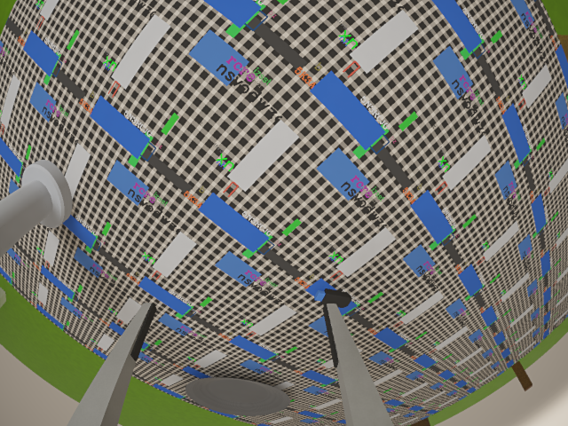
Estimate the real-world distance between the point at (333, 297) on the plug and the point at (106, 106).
about 336 millimeters
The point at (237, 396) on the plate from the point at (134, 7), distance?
about 659 millimeters
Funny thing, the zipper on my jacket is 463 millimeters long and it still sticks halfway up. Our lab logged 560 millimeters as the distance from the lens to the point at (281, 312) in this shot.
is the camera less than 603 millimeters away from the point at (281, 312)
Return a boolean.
true
